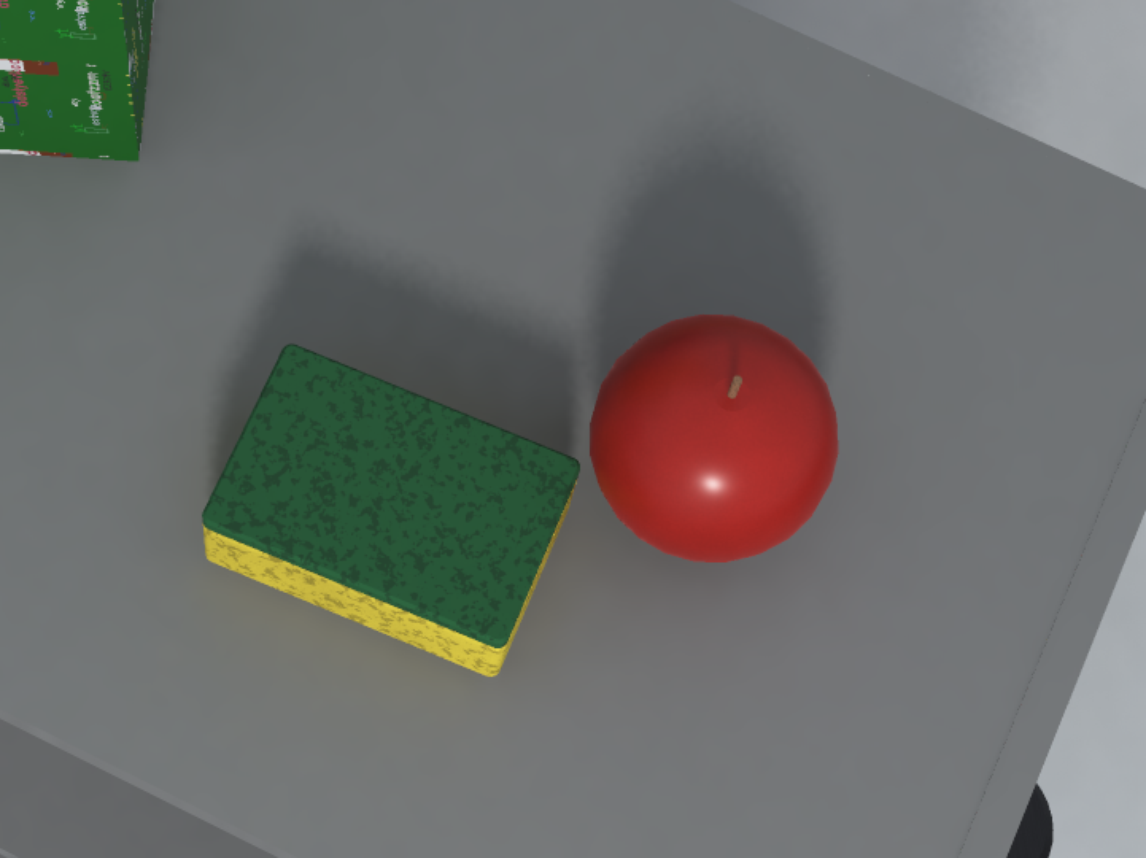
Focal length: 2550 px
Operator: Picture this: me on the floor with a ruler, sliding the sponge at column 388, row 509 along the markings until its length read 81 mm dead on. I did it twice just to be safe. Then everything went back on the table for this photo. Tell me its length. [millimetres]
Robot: 81 mm
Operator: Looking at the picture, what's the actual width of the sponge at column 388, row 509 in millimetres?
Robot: 58 mm
